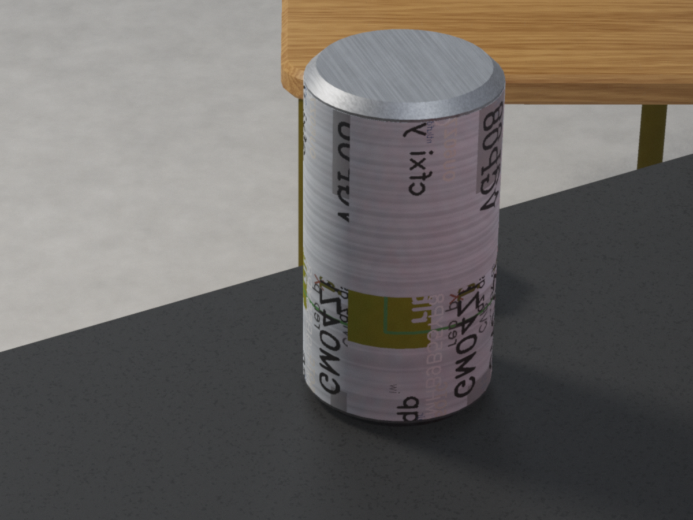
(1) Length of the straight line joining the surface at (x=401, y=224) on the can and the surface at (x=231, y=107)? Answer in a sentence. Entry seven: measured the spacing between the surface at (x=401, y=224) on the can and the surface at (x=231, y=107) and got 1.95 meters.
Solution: It comes to 1.95 meters.
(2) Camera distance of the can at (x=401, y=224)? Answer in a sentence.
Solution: The camera is 0.611 meters from the can at (x=401, y=224).
